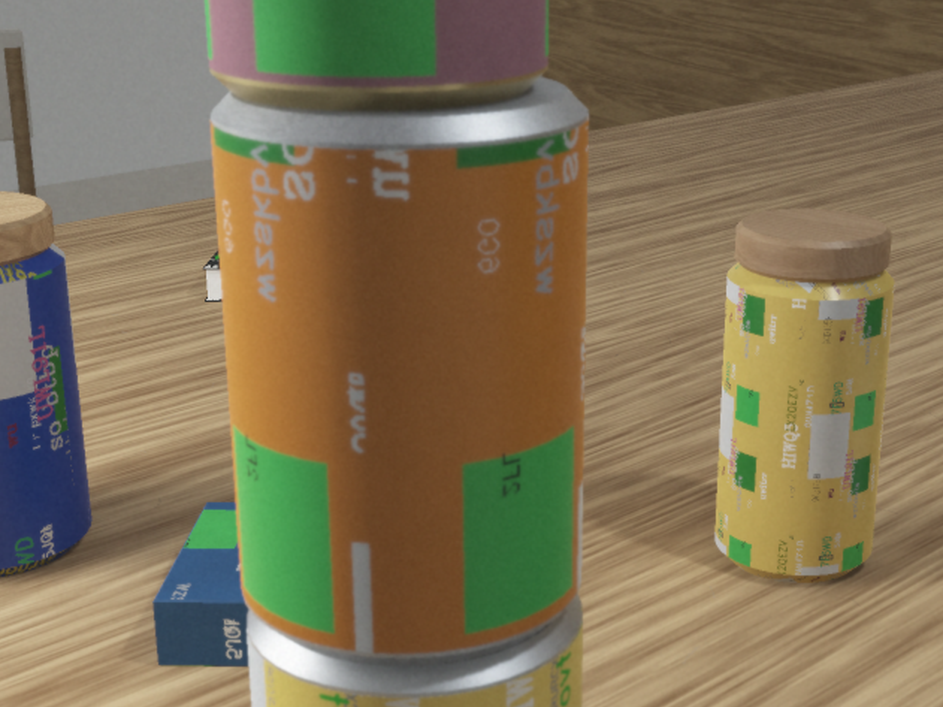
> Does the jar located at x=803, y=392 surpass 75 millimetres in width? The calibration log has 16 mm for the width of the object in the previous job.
no
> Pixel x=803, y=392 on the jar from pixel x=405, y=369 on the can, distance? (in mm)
304
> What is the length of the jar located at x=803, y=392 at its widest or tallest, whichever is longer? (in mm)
139
